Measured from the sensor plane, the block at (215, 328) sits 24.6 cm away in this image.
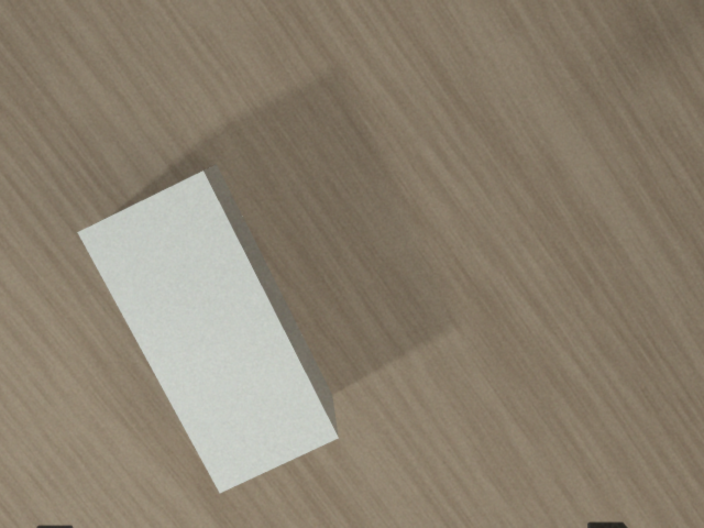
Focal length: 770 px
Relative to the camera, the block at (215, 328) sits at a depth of 24.6 cm.
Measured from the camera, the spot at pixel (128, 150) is 27.4 cm away.
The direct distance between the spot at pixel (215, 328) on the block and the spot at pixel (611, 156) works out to 15.7 cm.
